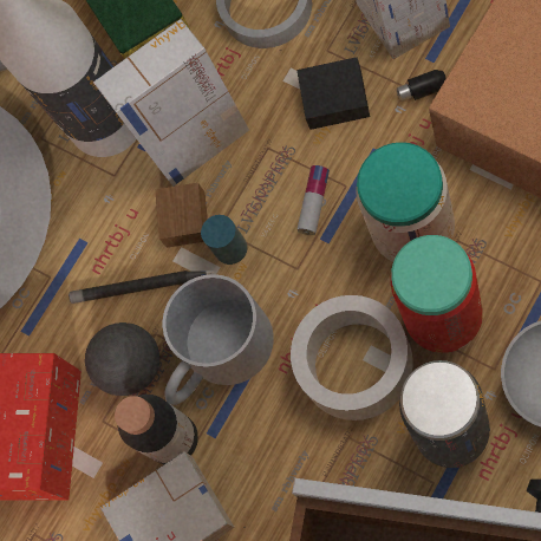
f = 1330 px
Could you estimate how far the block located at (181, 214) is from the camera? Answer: Approximately 49.4 in.
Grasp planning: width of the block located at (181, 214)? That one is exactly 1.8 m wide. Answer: That 1.8 m doesn't fit this picture. I'd estimate 1.8 in.
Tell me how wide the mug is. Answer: Approximately 3.6 in.
